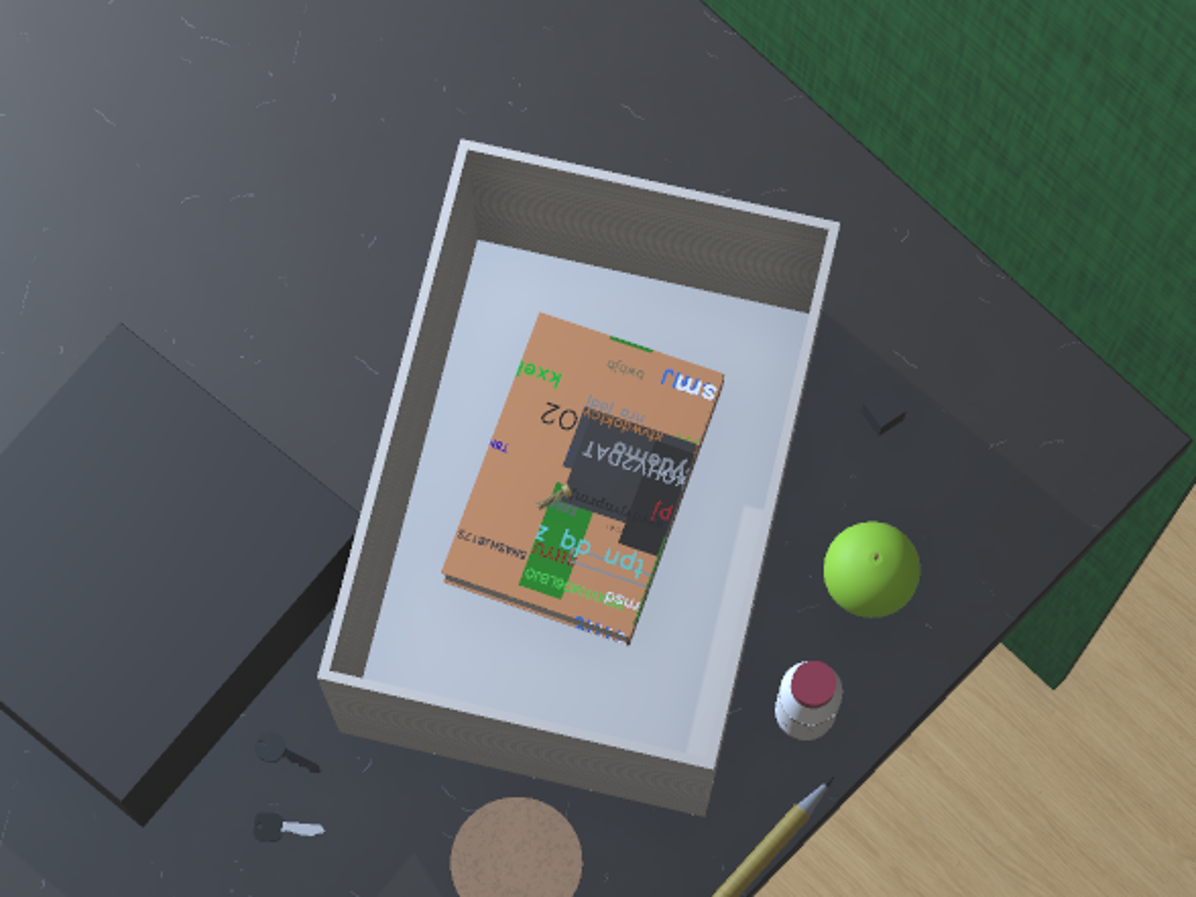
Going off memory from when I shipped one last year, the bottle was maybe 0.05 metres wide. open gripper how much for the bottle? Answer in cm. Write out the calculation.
Depth: about 203.5 cm
Edge pixels: (779, 690), (837, 709)
Size in pixels = sqrt((837 - 779)^2 + (709 - 690)^2) = 61 px
Focal length: about 3030 px
True size = depth * size in pixels / focal length = 203.5 * 61 / 3030 = 4.1 cm
